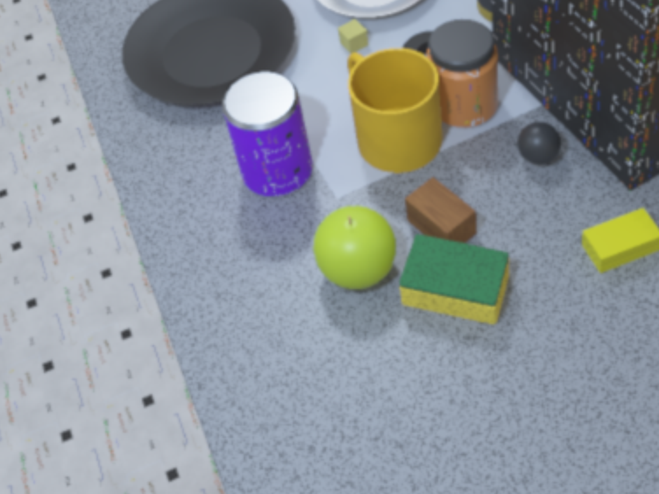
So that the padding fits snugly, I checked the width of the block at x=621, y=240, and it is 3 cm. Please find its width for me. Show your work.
Actual size ≈ 3.0 cm (as stated)
There's nothing to calculate: the width is 3.0 cm.
